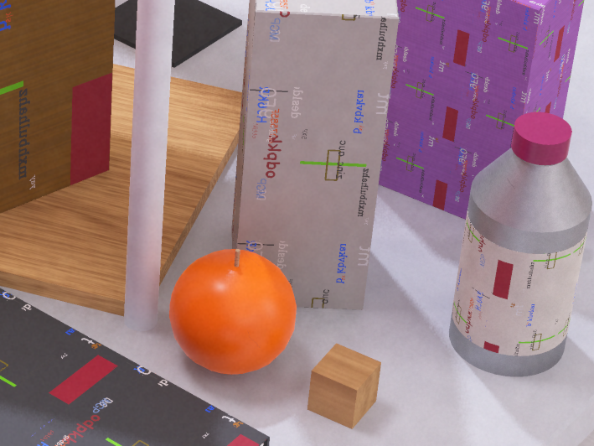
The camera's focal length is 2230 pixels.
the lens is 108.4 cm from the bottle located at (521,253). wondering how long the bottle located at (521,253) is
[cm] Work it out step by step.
Depth = 108.4 cm, as given
Opposite edges: (501, 375), (545, 112)
Span in the image = √((545 - 501)² + (375 - 112)²) = 267 px
Real span = depth · span in the image / focal length = 108.4 · 267 / 2230 = 13.0 cm
